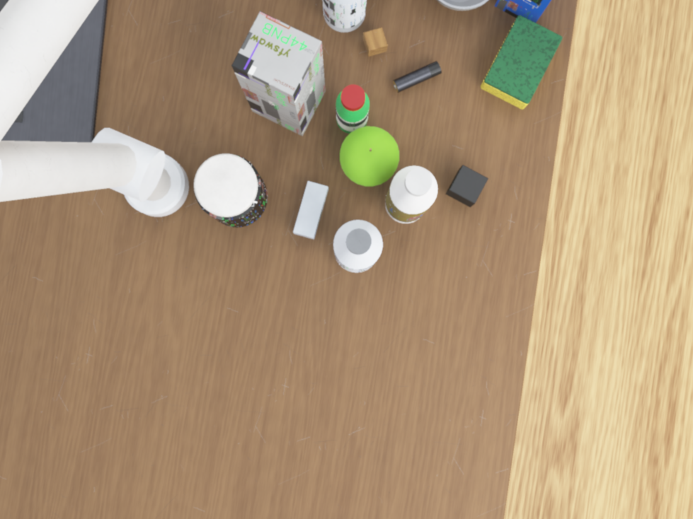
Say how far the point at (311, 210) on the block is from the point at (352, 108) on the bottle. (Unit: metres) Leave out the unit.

0.153

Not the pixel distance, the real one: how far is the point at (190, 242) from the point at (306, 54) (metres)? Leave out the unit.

0.324

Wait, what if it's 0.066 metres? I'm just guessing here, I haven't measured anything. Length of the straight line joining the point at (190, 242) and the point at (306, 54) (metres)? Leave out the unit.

0.324

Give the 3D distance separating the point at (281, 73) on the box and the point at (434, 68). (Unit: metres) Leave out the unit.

0.272

